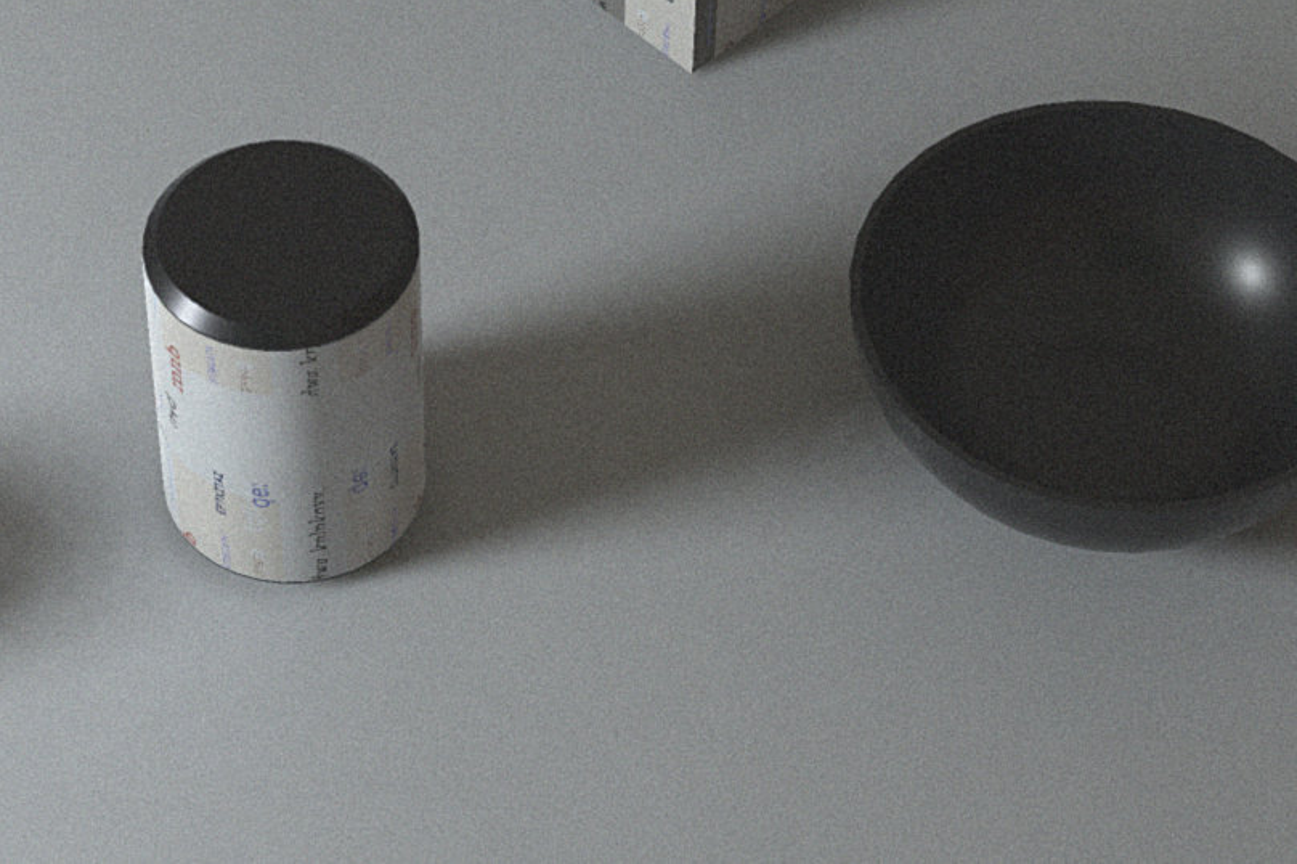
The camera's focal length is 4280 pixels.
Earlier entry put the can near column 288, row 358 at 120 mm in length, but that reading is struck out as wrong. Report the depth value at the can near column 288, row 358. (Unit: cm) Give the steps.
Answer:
Real span ≈ 12.5 cm
Edges: (278, 140), (288, 581)
Apparent span = sqrt((288 - 278)^2 + (581 - 140)^2) = 441 px
Depth = focal length * real span / apparent span = 4280 * 12.5 / 441 = 121.3 cm
